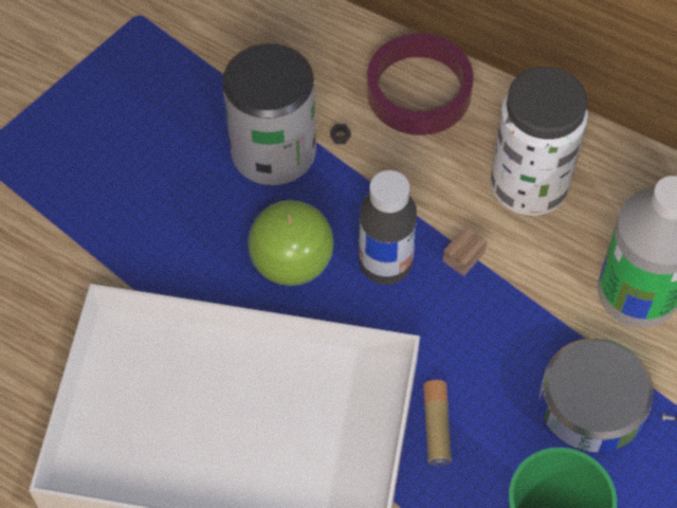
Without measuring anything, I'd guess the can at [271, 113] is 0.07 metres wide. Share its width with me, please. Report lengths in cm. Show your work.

Depth ≈ 119.9 cm
Edges: (226, 116), (315, 112)
Apparent size = √((315 - 226)² + (116 - 112)²) = 89 px
Focal length ≈ 1470 px
Actual size = depth · apparent size / focal length = 119.9 · 89 / 1470 = 7.3 cm
